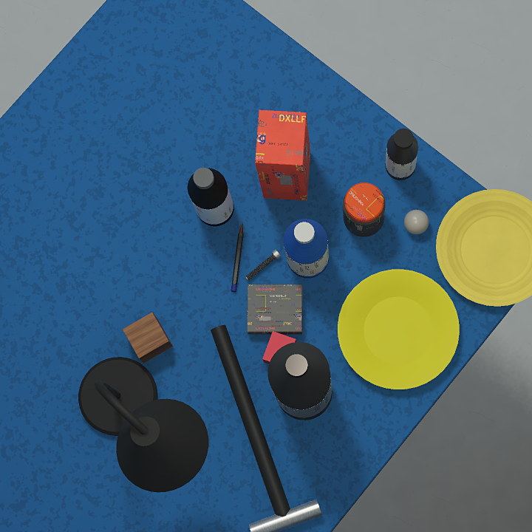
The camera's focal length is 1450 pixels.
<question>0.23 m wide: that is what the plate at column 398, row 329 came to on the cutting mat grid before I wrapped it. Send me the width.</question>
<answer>0.23 m.</answer>
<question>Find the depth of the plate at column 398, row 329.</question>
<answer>Around 2.77 m.</answer>
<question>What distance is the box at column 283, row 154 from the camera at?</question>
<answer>Around 2.59 m.</answer>
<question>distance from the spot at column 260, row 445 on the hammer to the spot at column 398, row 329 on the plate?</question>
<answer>Around 0.34 m.</answer>
